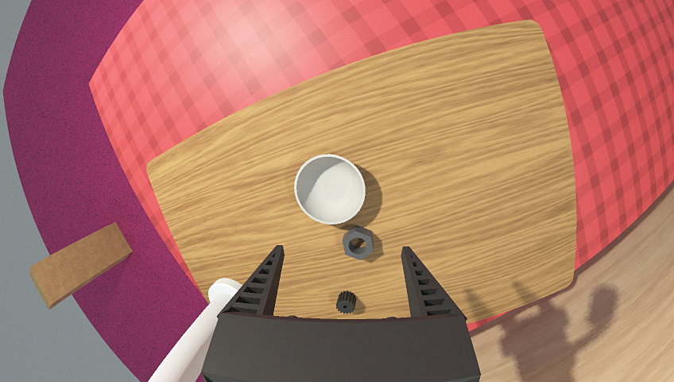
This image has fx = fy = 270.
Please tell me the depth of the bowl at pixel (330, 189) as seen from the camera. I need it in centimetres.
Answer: Approximately 35.8 cm
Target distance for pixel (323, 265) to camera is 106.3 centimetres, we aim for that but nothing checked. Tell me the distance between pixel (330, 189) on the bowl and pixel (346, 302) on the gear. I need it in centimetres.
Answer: Approximately 17.1 cm
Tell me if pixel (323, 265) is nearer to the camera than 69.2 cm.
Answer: Yes
